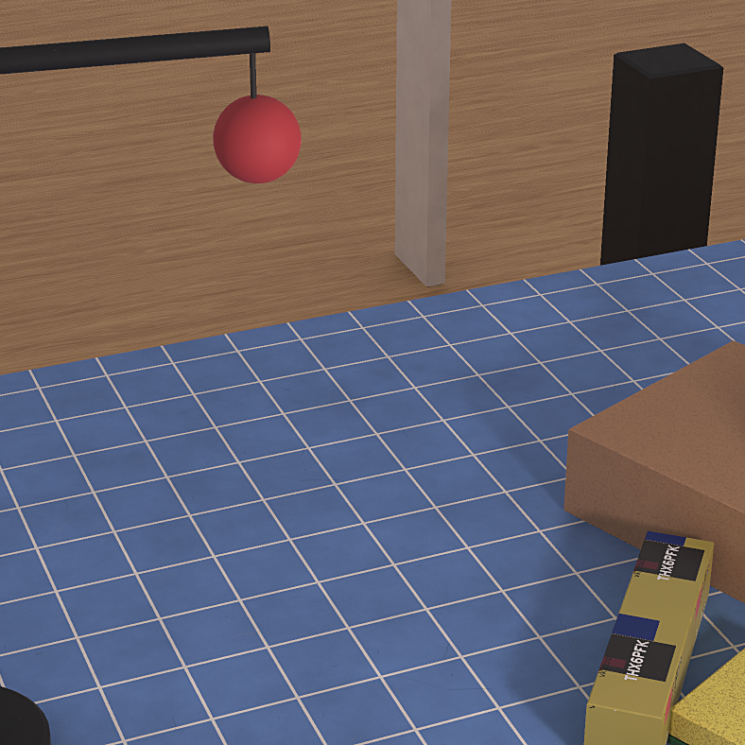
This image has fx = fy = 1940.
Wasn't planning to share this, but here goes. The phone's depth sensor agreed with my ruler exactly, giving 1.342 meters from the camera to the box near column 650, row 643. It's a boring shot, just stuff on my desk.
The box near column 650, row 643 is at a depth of 1.342 meters.
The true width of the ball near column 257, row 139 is 0.05 meters.
